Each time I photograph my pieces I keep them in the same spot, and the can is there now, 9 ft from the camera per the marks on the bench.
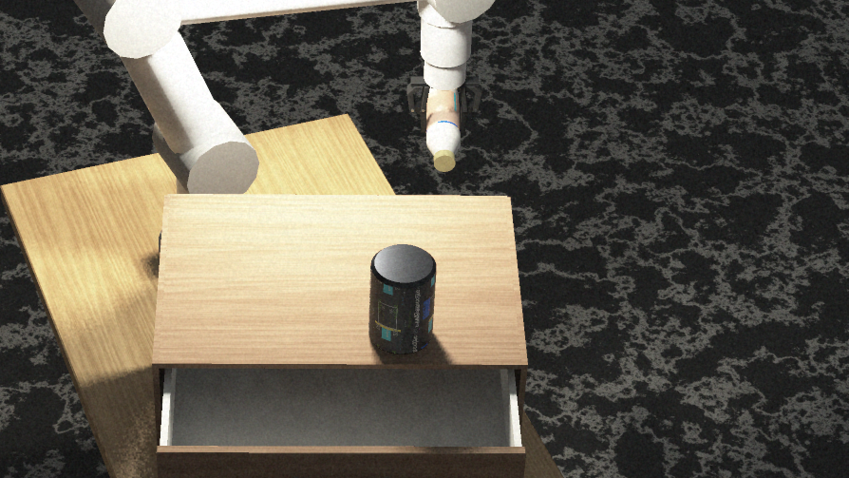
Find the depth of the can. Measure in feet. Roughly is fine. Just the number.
9
